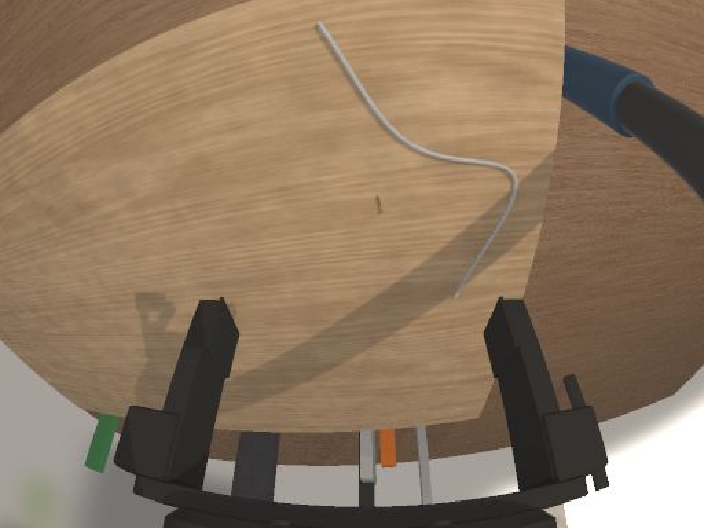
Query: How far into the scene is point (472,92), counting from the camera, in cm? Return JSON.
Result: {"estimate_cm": 32.4}
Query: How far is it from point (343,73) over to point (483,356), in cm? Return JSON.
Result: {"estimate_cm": 60.8}
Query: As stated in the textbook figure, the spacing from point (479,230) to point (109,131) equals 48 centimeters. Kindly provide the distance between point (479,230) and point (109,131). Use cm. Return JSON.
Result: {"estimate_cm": 48}
